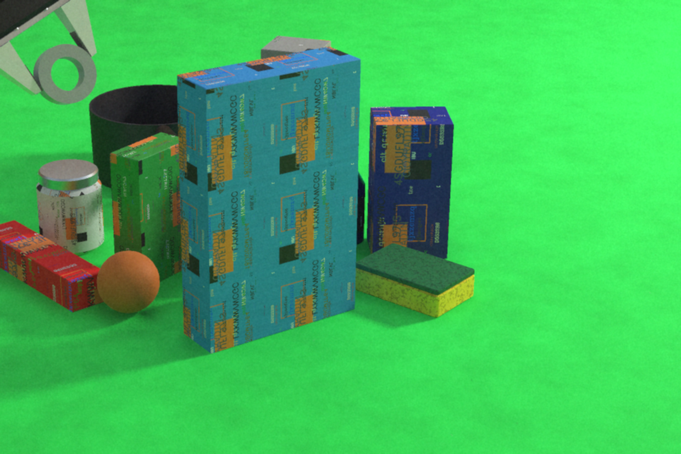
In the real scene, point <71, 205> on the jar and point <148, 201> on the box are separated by 0.13 m, point to point.
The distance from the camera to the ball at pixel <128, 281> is 1.54 m.
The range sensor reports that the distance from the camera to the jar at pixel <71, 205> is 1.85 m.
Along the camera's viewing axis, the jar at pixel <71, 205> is 1.85 m out.
